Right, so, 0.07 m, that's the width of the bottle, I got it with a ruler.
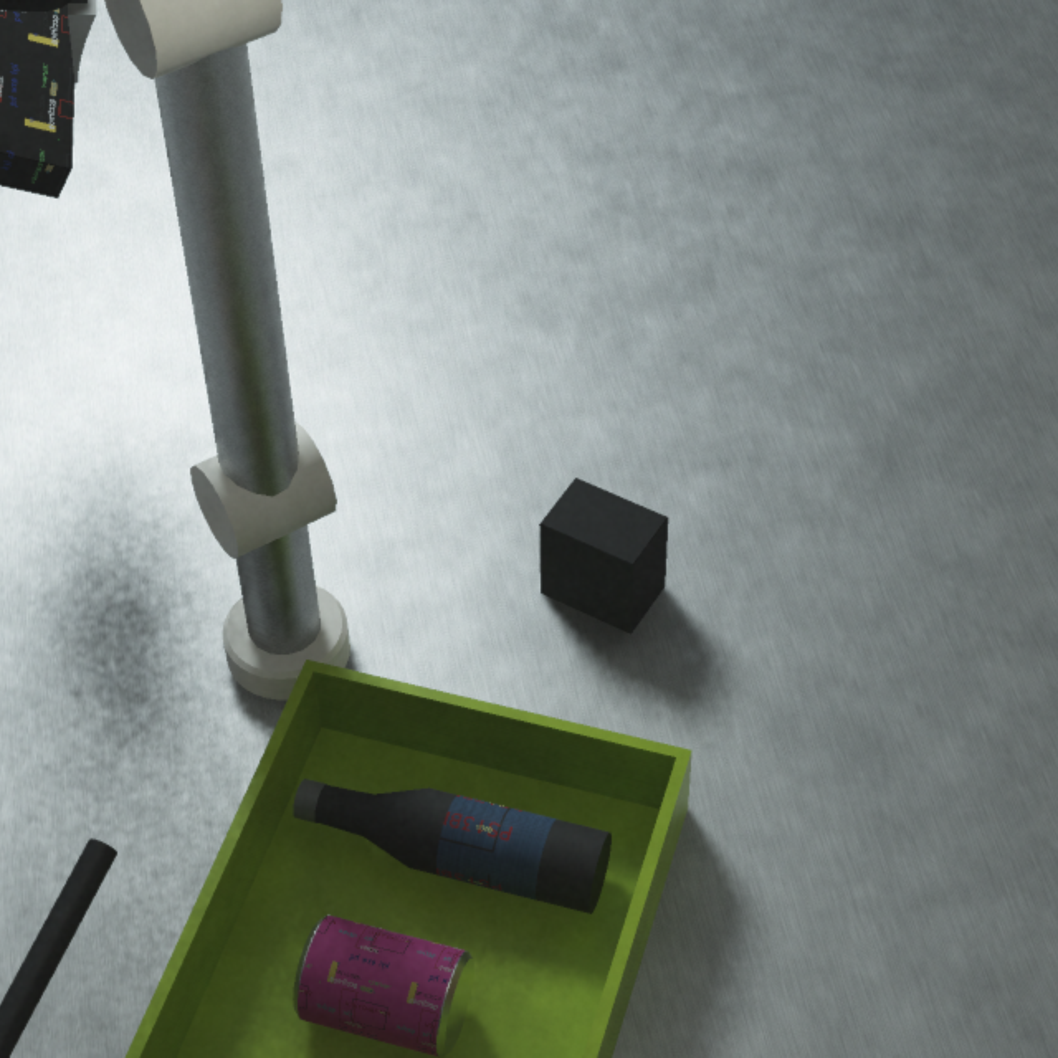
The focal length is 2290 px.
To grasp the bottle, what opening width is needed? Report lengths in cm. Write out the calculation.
Real size = 7.0 cm, as given
There's nothing to calculate: the width is 7.0 cm.
